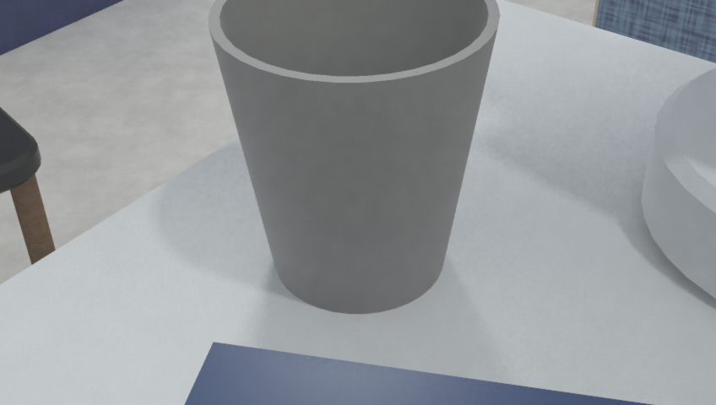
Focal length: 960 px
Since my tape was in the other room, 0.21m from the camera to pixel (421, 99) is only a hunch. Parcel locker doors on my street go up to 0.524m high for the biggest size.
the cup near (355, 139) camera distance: 0.236m
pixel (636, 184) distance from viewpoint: 0.333m
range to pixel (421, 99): 0.232m
